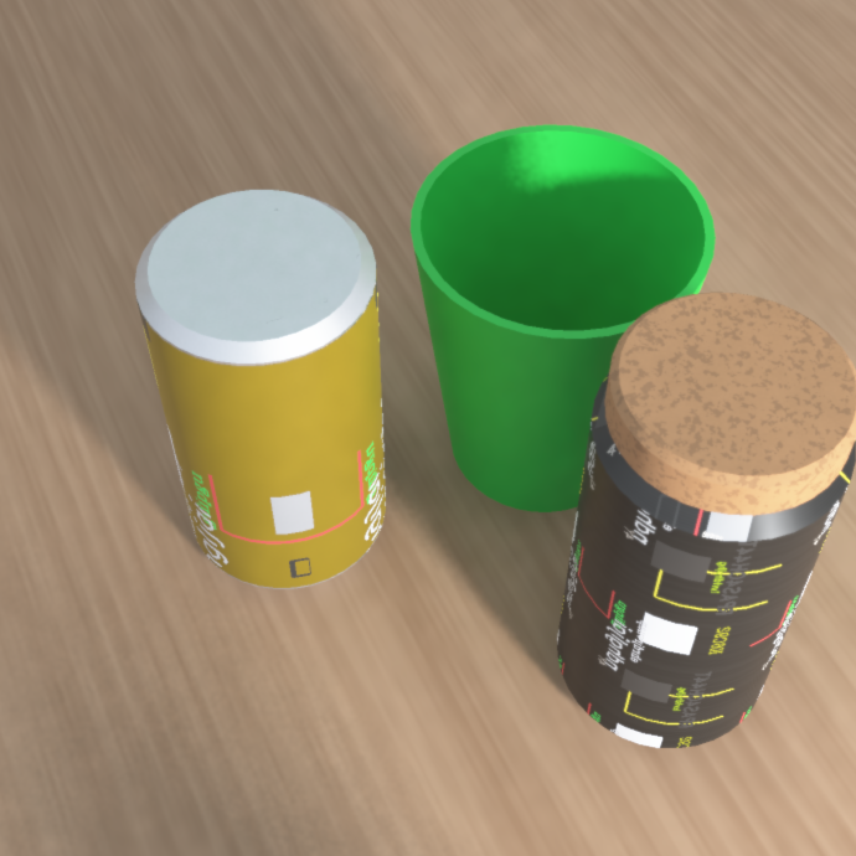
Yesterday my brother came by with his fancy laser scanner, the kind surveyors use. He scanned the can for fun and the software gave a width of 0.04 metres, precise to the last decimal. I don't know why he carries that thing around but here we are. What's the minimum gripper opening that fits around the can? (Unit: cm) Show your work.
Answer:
Actual size = 4.0 cm (your figure)
So the width is 4.0 cm.
